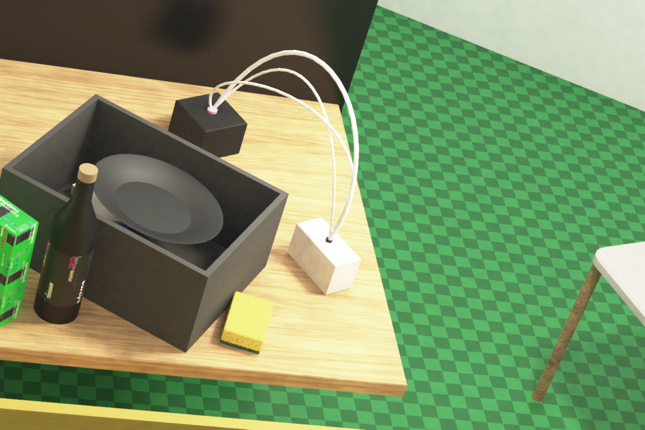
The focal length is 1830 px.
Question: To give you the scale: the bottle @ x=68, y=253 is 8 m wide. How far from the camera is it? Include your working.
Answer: 8 m can't be right, so I'll go by the picture.
True size ≈ 7.5 cm
Edge pixels: (48, 238), (94, 248)
Apparent size = √((94 - 48)² + (248 - 238)²) = 47 px
Distance from the camera = focal length · true size / apparent size = 1830 · 7.5 / 47 = 292.0 cm
